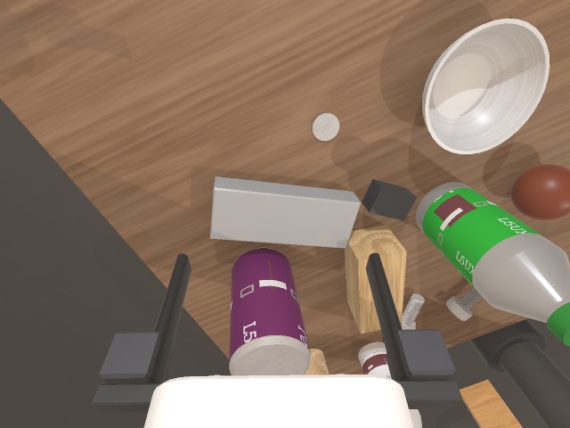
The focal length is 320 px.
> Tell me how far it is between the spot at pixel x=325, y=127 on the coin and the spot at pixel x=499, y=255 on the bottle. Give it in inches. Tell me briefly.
approx 6.8 in
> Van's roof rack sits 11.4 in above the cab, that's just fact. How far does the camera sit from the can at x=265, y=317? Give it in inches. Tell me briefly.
That's 10 in.
